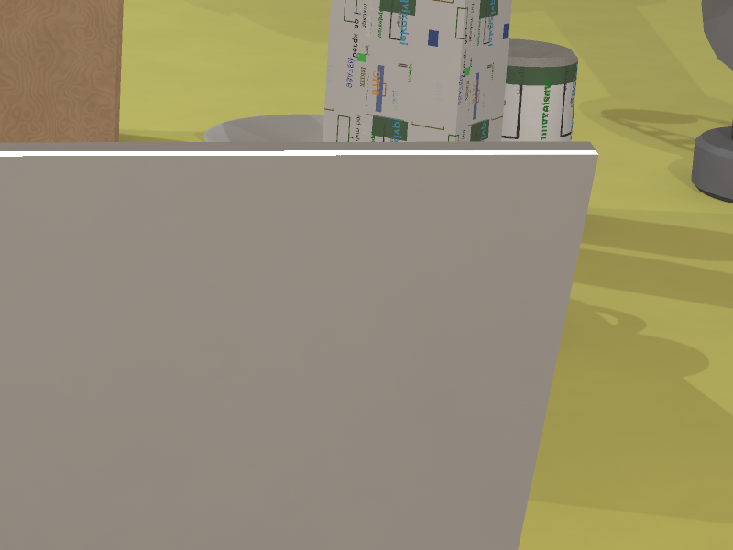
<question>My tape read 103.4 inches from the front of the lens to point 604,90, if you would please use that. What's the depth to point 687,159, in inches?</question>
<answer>91.2 inches.</answer>
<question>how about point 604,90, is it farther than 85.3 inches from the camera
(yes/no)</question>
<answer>Yes.</answer>
